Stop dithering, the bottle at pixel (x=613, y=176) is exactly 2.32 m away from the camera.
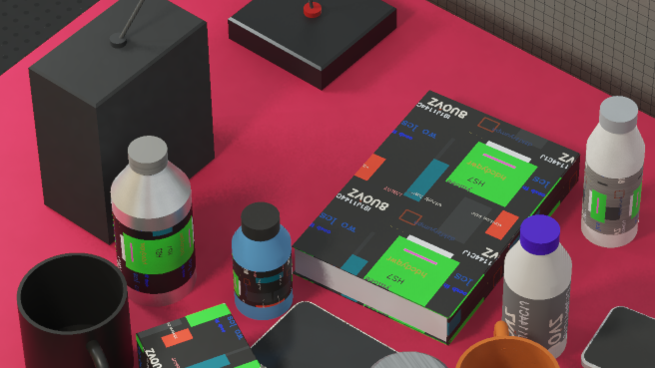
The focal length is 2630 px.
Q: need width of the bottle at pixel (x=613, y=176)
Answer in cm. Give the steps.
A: Distance = 232.0 cm (as stated)
Edge pixels: (585, 169), (642, 174)
Span in the image = √((642 − 585)² + (174 − 169)²) = 57 px
Physical span = distance × span in the image ÷ focal length = 232.0 × 57 ÷ 2630 = 5.0 cm
